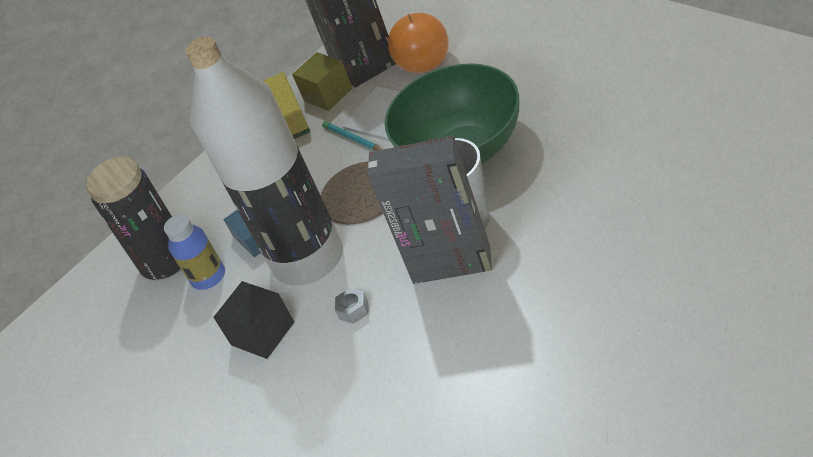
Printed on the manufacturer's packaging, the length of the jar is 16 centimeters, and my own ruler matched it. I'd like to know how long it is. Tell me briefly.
Along its longest axis, the jar measures 16 centimeters.
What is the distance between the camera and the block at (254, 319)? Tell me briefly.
Relative to the camera, the block at (254, 319) sits at a depth of 121 centimeters.
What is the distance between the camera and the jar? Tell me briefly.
The distance between the lens and the jar is 129 centimeters.
